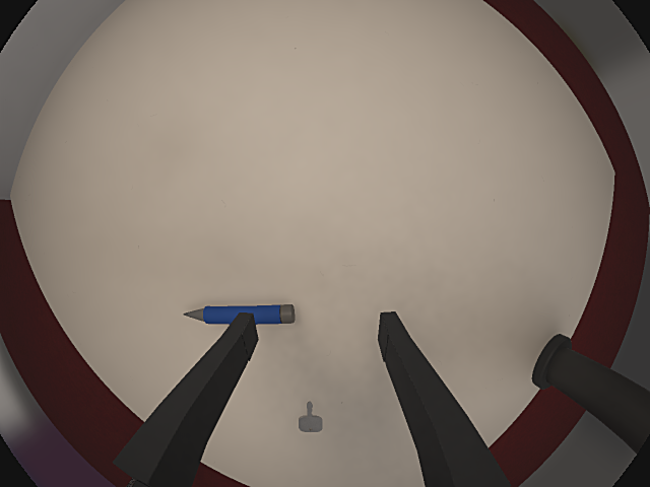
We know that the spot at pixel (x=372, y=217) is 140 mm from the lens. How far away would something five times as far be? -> 700 mm.
